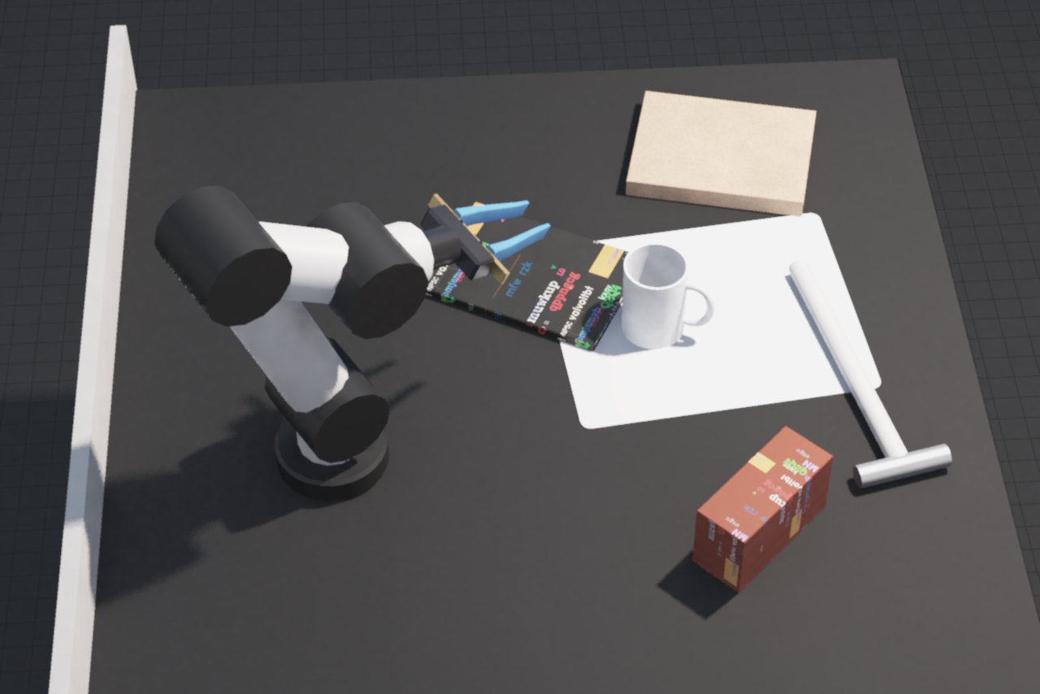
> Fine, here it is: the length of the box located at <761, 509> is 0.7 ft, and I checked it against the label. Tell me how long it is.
0.7 ft
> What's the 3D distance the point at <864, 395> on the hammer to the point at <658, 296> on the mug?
about 1 ft
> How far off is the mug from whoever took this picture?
about 10.1 ft
